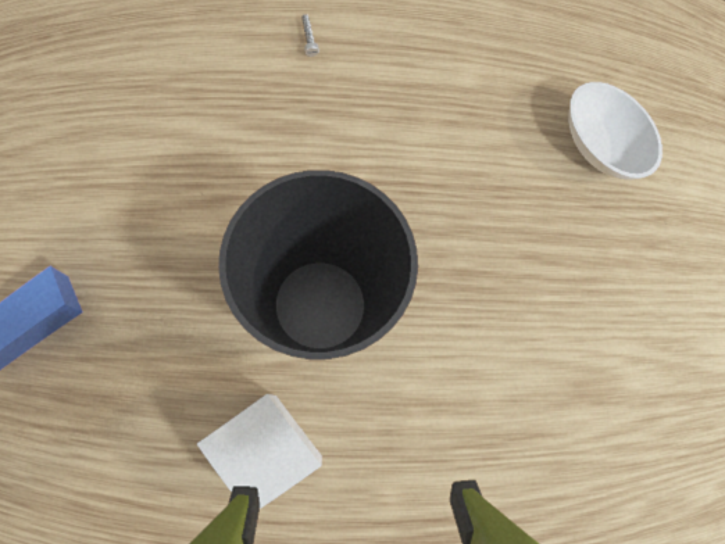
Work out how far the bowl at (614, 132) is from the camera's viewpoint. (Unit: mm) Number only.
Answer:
332
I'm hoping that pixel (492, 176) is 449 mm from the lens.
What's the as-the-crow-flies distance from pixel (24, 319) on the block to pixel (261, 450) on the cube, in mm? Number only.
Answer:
174
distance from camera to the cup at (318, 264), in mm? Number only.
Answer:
279
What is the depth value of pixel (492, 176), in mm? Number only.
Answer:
312
